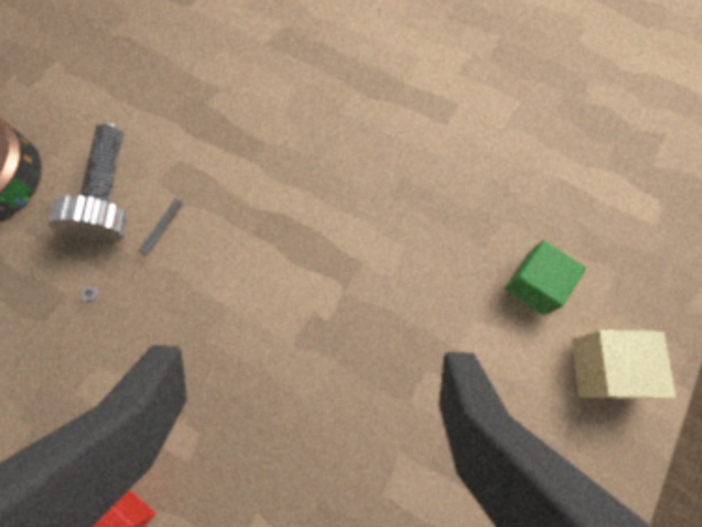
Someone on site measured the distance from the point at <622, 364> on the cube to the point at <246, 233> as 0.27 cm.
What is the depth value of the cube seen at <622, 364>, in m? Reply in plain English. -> 0.283 m from the camera.
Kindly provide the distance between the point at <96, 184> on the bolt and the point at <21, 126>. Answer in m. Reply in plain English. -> 0.118 m or so.
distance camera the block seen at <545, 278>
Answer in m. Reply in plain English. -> The depth is 0.305 m.
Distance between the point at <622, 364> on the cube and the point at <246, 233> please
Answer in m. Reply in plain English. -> About 0.266 m, going by the photo. Is 0.27 cm a typo?
